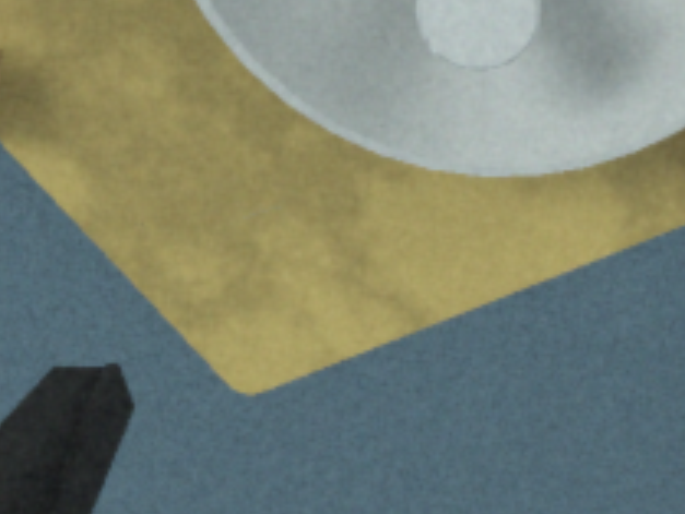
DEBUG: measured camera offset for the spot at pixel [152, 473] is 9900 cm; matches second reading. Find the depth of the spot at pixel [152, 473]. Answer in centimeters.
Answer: It looks closer to 41.7 cm, so I'd double-check that 9900 cm.
